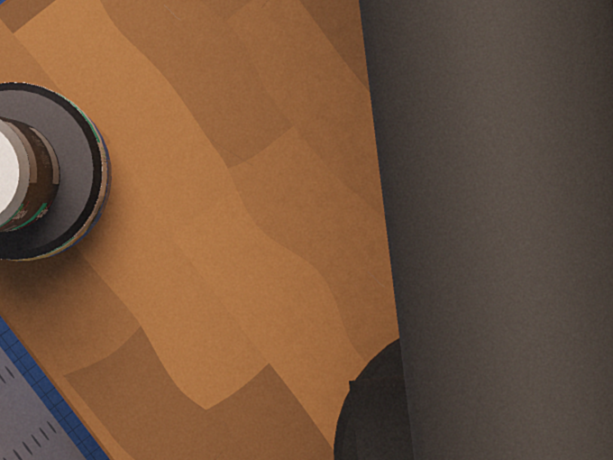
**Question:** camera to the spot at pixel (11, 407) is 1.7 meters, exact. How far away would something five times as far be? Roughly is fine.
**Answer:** 8.5 meters

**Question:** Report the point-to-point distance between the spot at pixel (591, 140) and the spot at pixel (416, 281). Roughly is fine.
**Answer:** 0.06 meters

